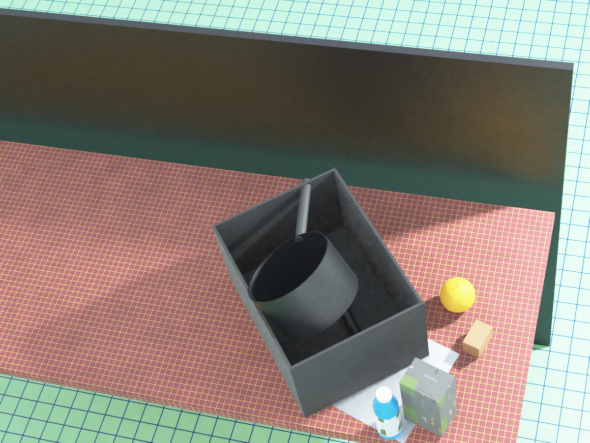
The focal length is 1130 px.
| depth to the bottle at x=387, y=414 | 7.3 feet |
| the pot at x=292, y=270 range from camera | 7.9 feet |
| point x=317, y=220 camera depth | 8.5 feet |
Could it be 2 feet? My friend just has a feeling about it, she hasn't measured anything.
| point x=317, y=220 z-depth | 8.5 feet |
